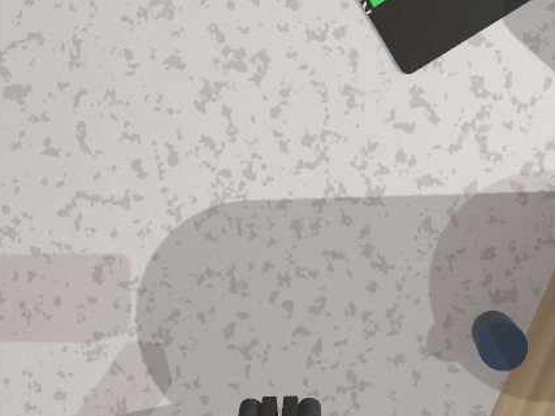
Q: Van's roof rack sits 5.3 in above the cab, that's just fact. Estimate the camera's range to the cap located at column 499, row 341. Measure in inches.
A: around 7.9 in
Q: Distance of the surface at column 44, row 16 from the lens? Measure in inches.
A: around 10.6 in
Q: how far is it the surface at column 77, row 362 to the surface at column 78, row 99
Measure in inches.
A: around 3.8 in
